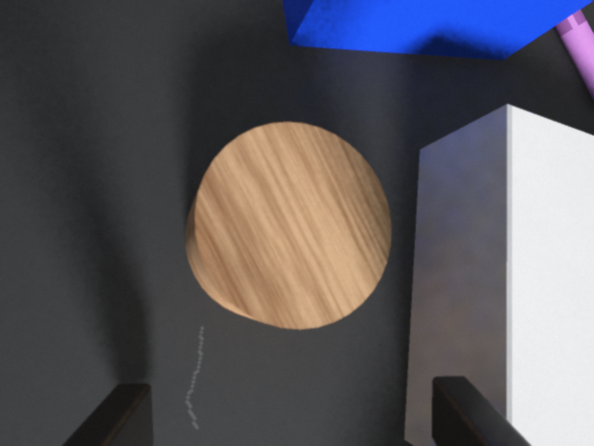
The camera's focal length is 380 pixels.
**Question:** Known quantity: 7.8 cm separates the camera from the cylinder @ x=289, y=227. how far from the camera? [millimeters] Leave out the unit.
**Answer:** 78

